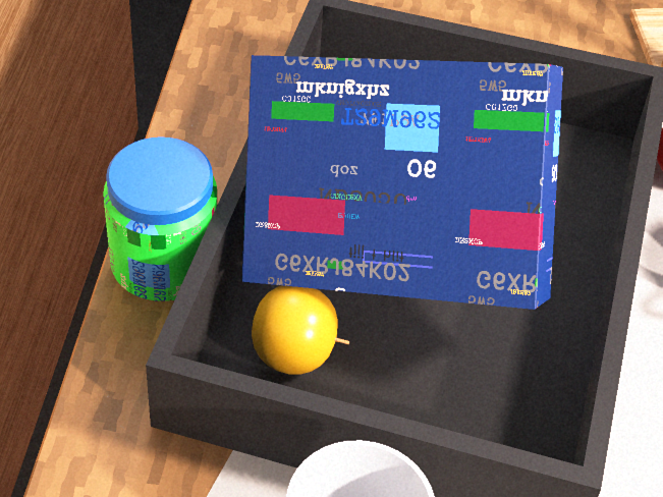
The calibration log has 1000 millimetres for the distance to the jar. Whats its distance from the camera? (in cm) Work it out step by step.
Depth ~ 100.0 cm (from the question)
Answer: 100.0 cm
